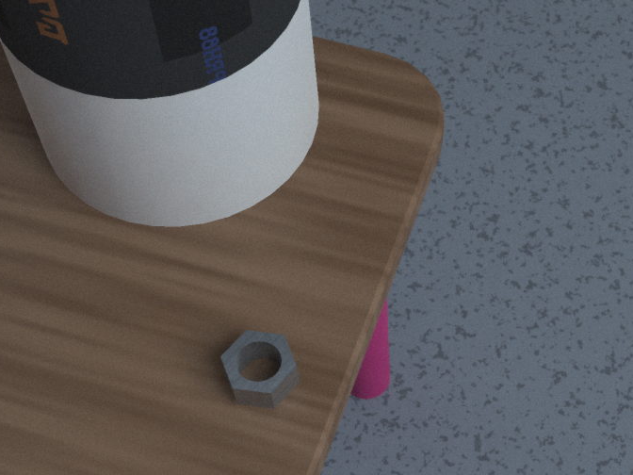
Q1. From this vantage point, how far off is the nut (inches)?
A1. 9.9 in

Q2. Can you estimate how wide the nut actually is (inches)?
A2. 0.5 in

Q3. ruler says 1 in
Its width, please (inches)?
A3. 1 in

